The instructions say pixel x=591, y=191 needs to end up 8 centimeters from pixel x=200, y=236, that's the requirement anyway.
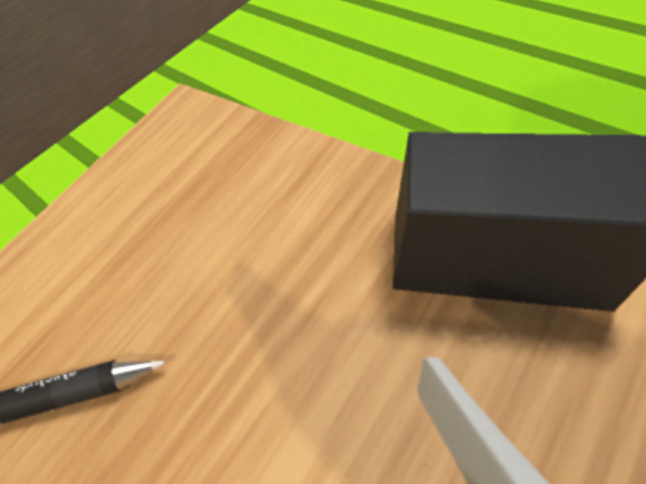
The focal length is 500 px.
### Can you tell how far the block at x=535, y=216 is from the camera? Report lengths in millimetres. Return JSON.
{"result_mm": 165}

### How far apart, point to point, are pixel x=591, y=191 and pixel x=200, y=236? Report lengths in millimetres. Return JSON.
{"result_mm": 142}

